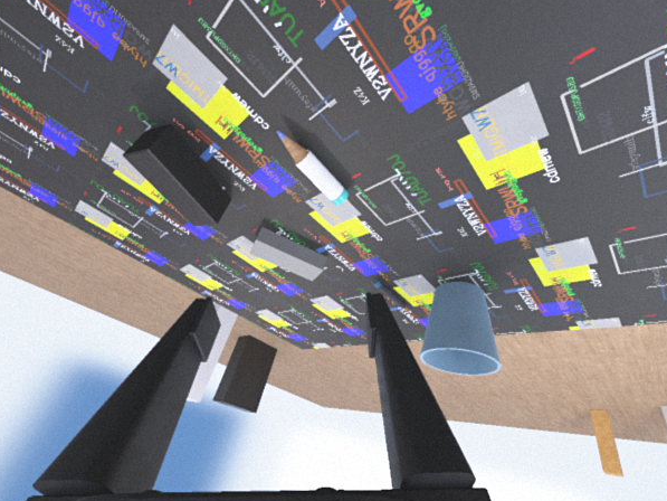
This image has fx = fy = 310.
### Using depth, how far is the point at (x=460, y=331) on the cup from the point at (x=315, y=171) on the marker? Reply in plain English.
Approximately 23 centimeters.

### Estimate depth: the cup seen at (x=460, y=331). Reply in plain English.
Around 33.6 centimeters.

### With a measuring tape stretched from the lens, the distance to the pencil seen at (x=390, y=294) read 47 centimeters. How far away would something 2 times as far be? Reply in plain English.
Going by the figure you gave, it's 94 centimeters.

